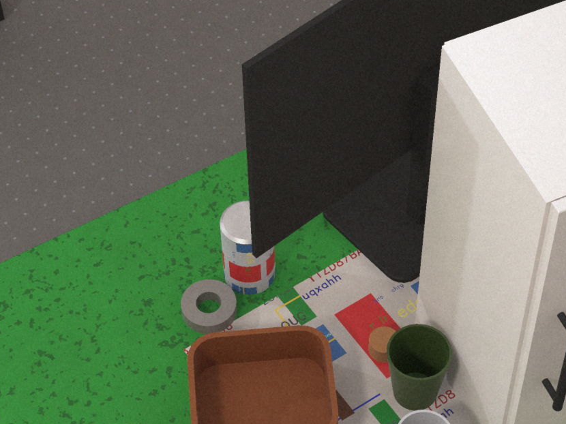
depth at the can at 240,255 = 1.97 m
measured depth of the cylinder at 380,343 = 1.97 m
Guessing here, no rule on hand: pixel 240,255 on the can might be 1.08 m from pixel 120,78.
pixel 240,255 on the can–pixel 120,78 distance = 1.17 m
